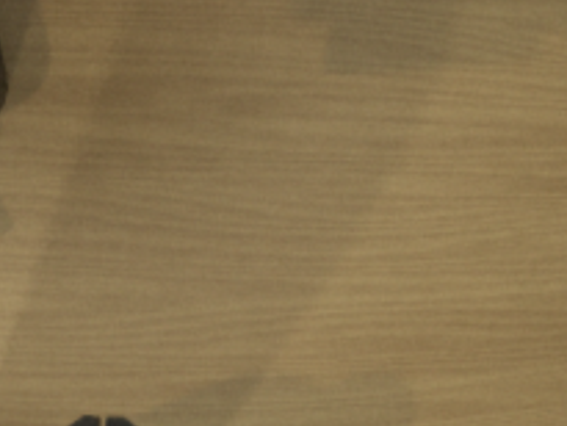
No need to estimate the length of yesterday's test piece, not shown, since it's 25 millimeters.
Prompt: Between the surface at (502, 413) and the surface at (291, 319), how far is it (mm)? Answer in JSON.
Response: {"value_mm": 90}

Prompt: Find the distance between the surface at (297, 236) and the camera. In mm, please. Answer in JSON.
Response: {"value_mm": 215}

